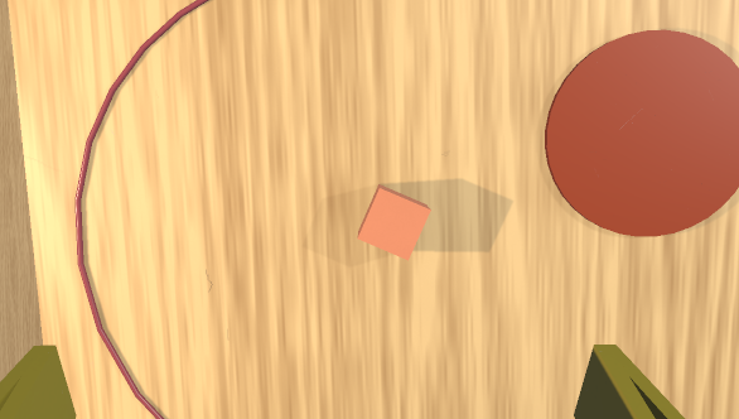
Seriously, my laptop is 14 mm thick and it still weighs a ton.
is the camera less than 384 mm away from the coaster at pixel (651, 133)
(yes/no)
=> Yes
